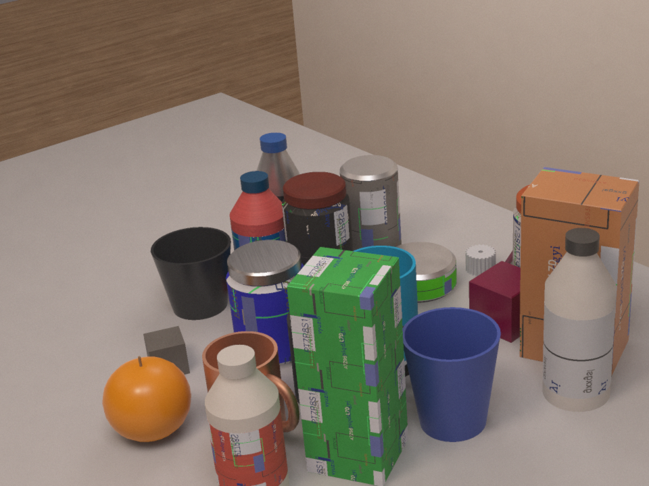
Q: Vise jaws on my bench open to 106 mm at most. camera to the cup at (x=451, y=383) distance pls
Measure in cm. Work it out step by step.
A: Real size: about 7.4 cm
Edges: (409, 374), (493, 374)
Size in pixels = 493 - 409 = 84 px
Focal length: about 1070 px
Distance = focal length * real size / size in pixels = 1070 * 7.4 / 84 = 94.3 cm
